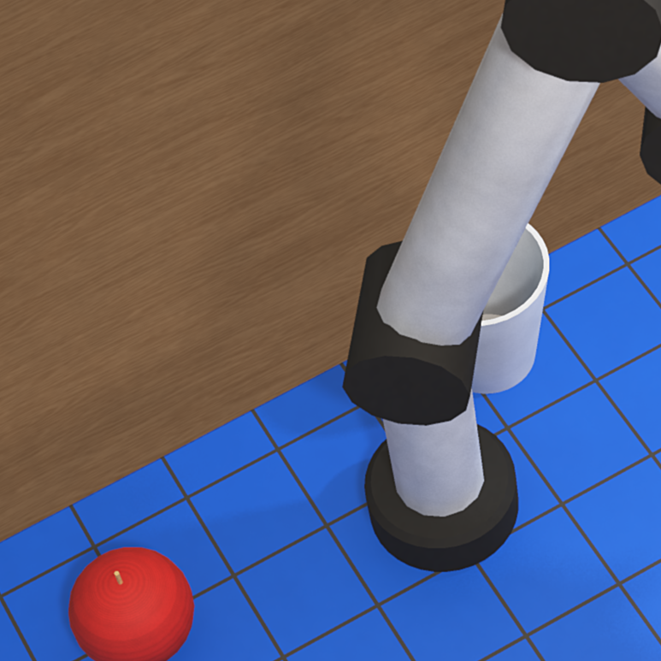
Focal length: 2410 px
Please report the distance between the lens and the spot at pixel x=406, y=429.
I'd say 1.23 meters.
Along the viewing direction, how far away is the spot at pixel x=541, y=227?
Roughly 2.39 meters from the viewpoint.
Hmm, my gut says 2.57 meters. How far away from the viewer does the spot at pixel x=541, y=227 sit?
Its depth is about 2.39 meters.
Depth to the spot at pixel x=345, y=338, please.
It's 2.34 meters away.
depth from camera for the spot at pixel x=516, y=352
Estimated at 1.35 meters.
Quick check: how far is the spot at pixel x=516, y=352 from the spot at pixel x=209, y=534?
I'd say 0.2 meters.
